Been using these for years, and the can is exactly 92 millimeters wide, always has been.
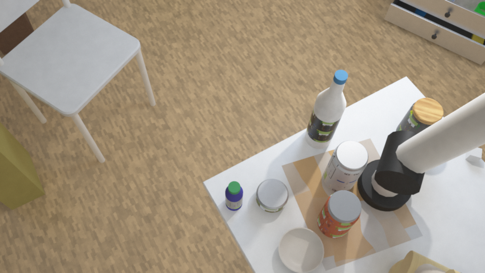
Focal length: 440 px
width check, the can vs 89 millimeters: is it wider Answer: yes
